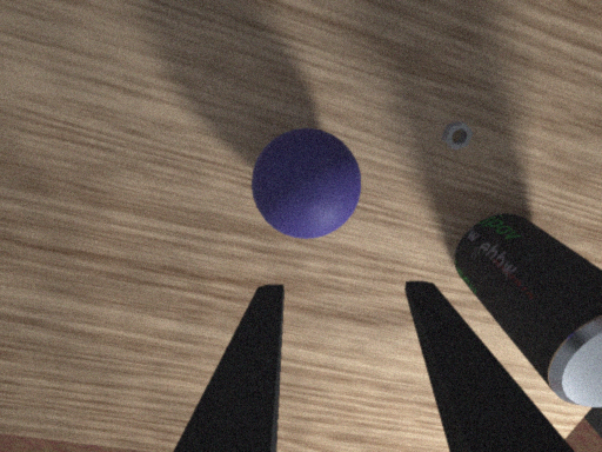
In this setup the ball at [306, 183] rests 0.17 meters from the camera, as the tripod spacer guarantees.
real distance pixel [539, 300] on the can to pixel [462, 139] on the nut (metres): 0.1
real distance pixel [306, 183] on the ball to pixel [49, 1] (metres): 0.15
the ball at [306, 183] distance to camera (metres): 0.17
